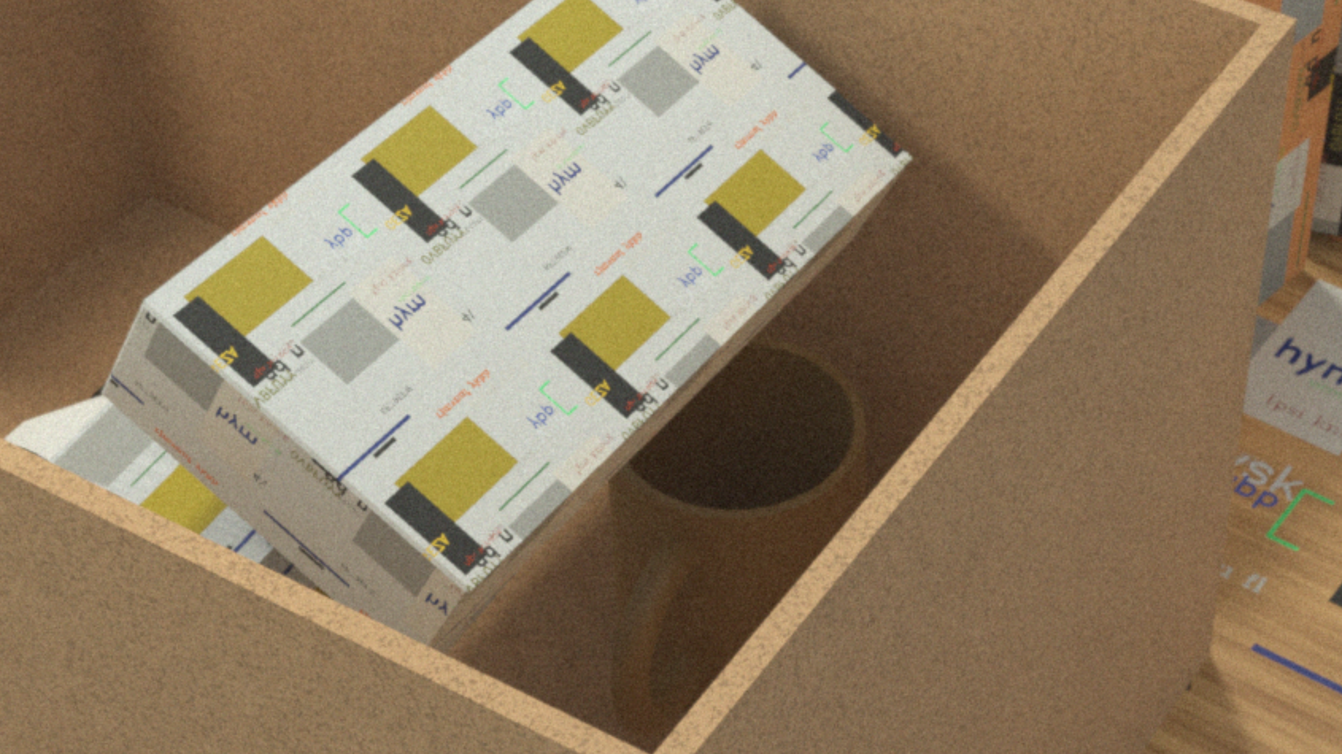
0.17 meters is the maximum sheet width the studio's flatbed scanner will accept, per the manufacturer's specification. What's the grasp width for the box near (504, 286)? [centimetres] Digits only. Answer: 9.2
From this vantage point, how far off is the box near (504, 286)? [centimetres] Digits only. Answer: 64.9
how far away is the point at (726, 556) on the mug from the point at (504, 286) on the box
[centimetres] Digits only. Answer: 13.7
